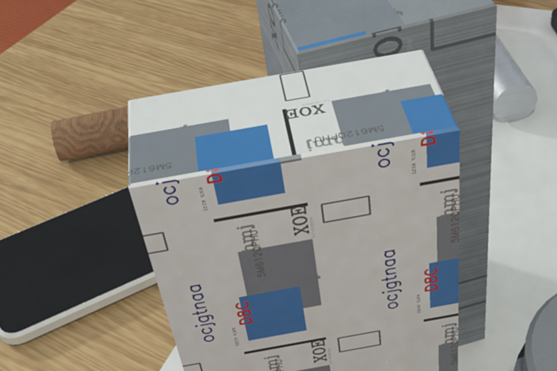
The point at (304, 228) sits 264 millimetres from the camera.
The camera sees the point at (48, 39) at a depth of 692 millimetres.
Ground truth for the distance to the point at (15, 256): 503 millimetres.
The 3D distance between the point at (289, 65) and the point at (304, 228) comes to 87 millimetres.
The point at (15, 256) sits 503 millimetres from the camera.
